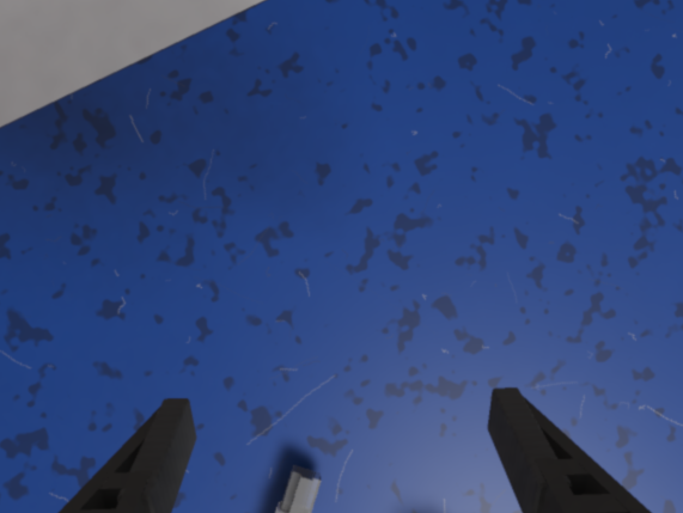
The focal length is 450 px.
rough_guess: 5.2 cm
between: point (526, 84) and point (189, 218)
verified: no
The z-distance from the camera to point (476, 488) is 19.3 cm.
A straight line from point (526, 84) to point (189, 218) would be 15.9 cm long.
